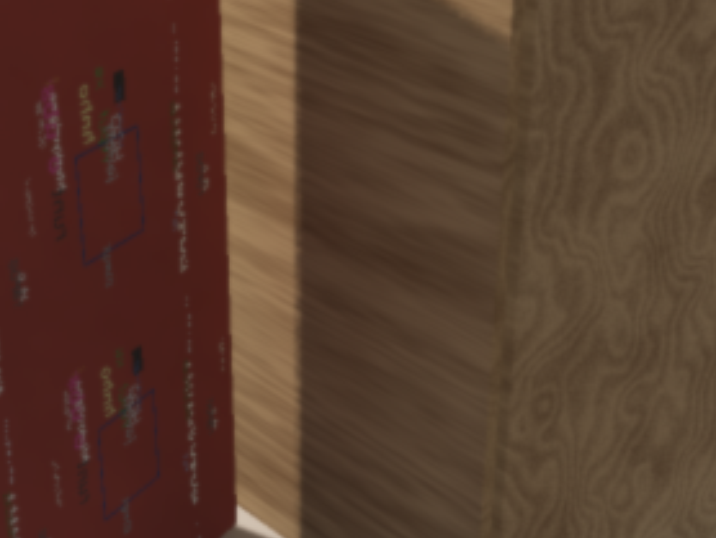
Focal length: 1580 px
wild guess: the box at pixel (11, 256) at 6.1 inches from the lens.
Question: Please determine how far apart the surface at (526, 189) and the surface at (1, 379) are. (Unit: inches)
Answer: 4.5

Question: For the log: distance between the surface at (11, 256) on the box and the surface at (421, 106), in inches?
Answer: 3.5

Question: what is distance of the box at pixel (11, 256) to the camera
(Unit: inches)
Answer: 12.6

